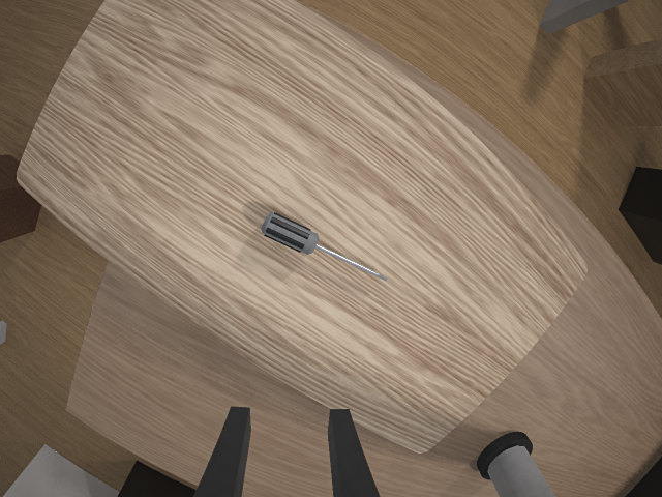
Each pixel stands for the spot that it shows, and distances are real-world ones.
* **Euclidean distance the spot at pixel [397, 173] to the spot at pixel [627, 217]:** 175.5cm.
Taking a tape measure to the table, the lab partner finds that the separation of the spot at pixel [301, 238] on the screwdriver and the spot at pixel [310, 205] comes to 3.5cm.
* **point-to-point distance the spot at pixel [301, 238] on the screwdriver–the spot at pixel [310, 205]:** 3.5cm.
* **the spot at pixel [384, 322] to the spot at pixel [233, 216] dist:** 18.5cm.
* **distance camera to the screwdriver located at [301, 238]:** 30.4cm.
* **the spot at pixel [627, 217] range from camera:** 130.5cm.
